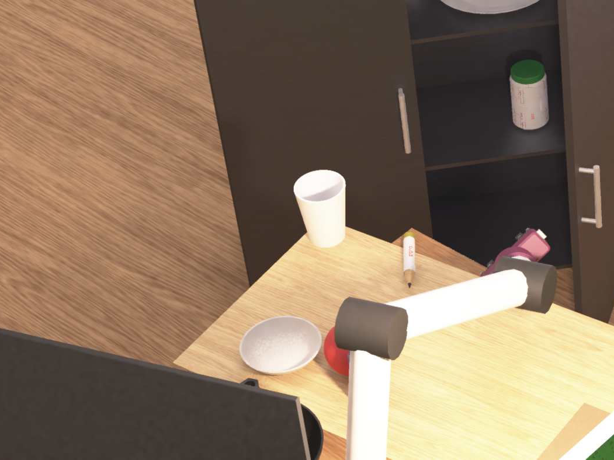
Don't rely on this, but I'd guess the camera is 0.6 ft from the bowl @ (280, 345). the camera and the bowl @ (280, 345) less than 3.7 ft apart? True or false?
False.
